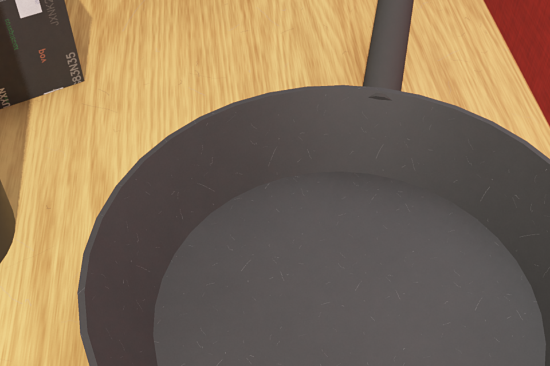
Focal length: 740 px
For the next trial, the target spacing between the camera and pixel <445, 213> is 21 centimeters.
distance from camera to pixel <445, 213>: 40 centimeters
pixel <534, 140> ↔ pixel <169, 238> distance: 23 centimeters
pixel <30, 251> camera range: 38 centimeters
